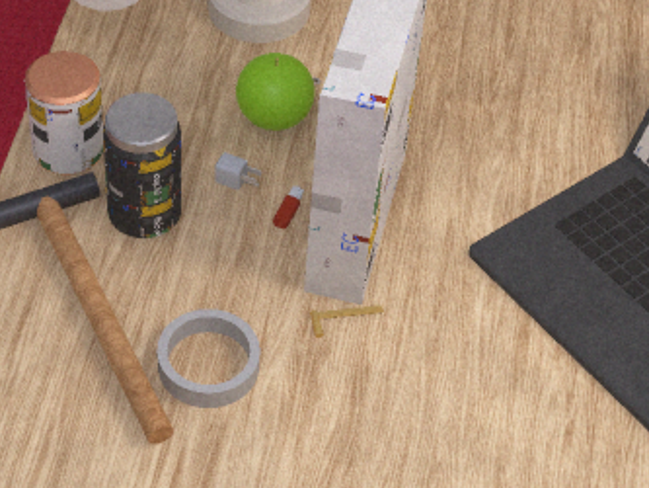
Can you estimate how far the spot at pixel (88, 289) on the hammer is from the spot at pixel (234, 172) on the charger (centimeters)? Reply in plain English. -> About 20 centimeters apart.
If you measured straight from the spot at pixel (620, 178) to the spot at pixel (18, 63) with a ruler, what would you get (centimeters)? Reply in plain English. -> ~129 centimeters
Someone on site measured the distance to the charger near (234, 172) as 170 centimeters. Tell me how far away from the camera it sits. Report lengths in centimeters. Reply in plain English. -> From what you told me, 170 centimeters.
